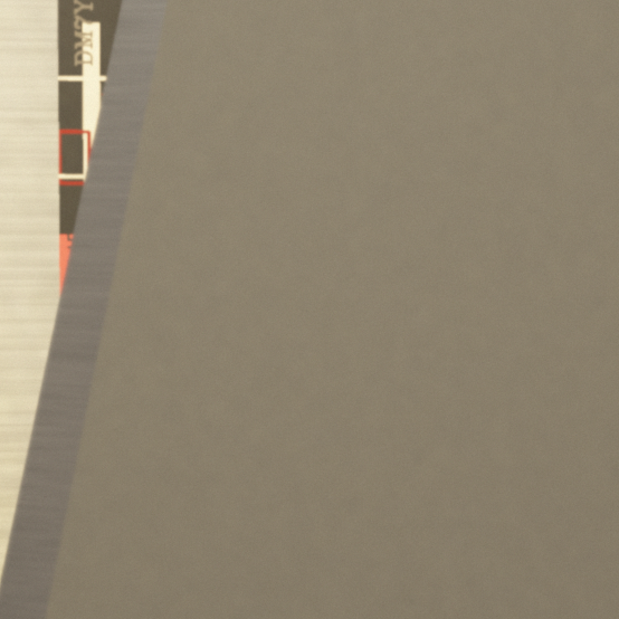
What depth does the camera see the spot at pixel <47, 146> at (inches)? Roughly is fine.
approx. 17 in
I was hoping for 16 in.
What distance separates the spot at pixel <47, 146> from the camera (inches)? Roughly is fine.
approx. 17 in
